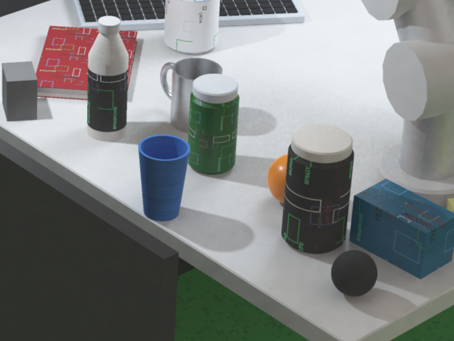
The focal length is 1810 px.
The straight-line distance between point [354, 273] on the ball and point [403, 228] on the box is 0.3 feet.
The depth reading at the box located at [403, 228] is 7.4 feet.
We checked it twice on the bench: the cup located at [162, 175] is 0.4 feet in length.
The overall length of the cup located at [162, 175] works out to 0.4 feet.
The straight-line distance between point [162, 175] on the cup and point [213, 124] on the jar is 0.5 feet.
